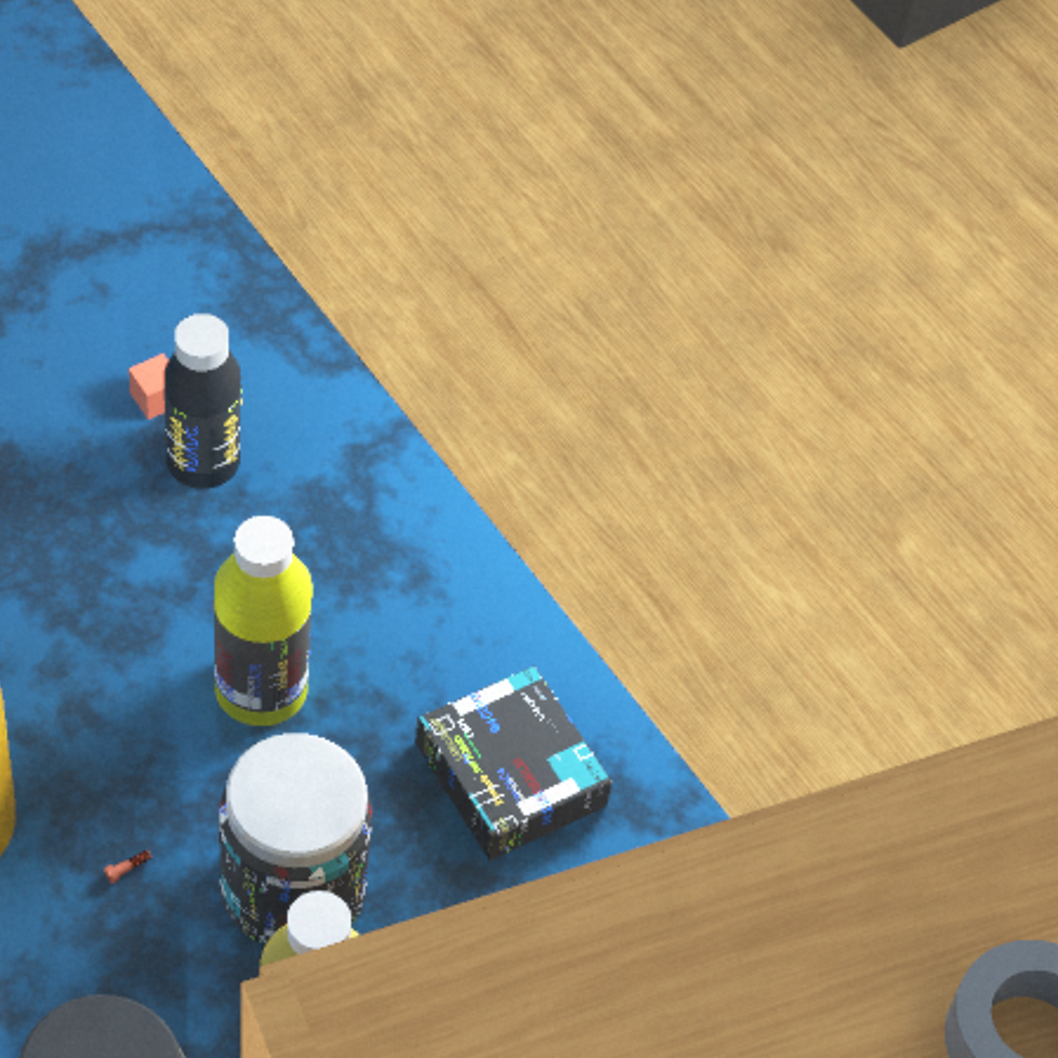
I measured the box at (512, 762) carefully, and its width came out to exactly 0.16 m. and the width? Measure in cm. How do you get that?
Physical size = 16.0 cm (your figure)
So the width is 16.0 cm.
